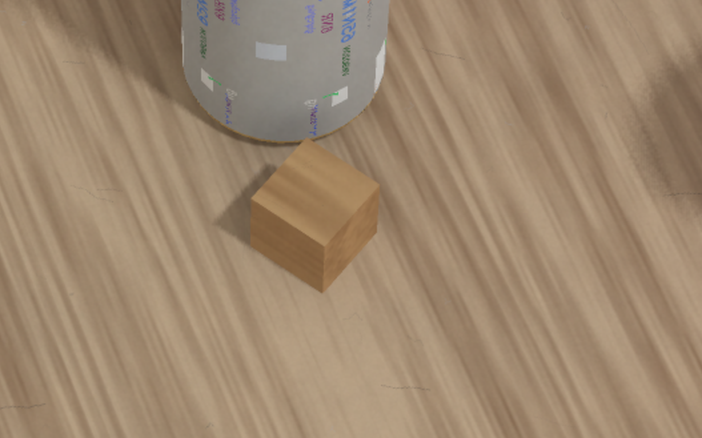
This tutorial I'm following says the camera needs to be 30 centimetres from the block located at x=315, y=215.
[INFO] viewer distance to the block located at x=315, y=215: 90.9 centimetres
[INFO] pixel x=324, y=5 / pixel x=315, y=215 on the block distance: 5.3 centimetres
